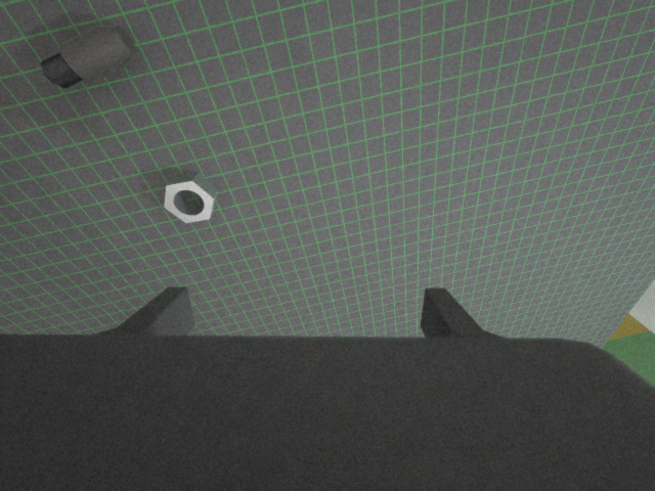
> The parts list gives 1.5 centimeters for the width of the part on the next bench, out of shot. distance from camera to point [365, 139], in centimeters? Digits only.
17
